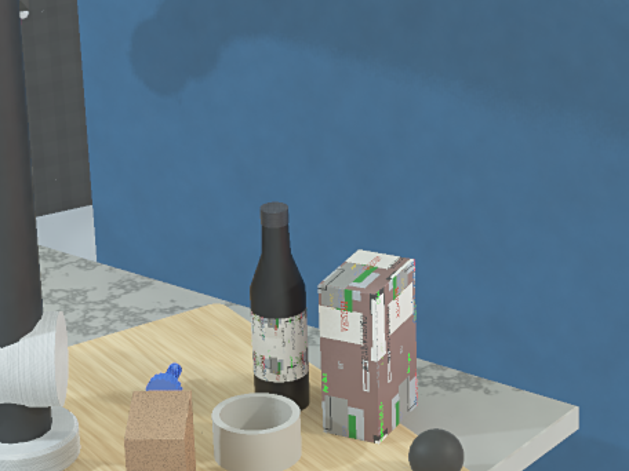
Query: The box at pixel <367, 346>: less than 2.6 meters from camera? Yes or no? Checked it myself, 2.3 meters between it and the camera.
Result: yes
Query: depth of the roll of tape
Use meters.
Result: 2.3 meters
